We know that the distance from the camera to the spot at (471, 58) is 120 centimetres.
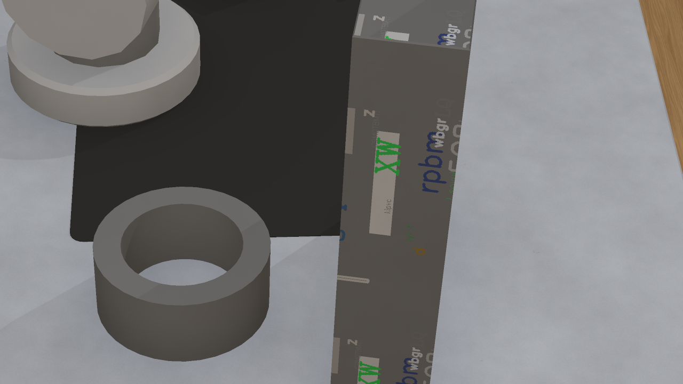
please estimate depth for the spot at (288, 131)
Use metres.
1.119

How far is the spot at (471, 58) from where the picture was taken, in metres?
1.2

